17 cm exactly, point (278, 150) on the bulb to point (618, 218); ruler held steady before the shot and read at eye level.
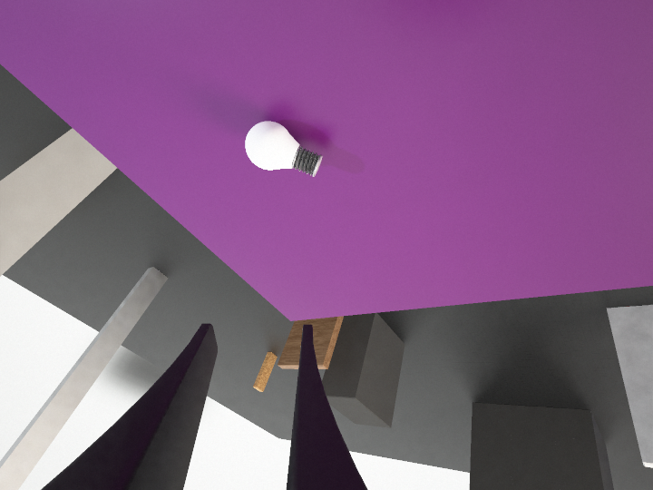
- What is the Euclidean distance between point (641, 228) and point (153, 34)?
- Going straight from point (641, 228) to point (153, 34) covers 25.6 cm.
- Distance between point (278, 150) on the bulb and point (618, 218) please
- A straight line from point (278, 150) on the bulb to point (618, 218) would be 17 cm long.
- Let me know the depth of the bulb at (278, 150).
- The depth of the bulb at (278, 150) is 17.8 cm.
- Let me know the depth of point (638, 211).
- The camera is separated from point (638, 211) by 16.9 cm.
